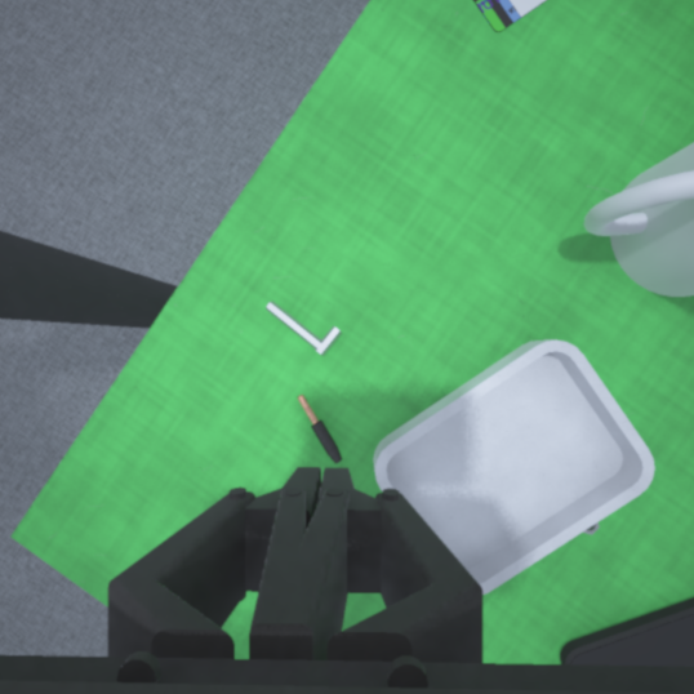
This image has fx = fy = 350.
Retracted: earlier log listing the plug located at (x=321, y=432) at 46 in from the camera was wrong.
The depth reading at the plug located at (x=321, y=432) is 7.6 in.
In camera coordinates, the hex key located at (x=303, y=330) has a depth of 7.6 in.
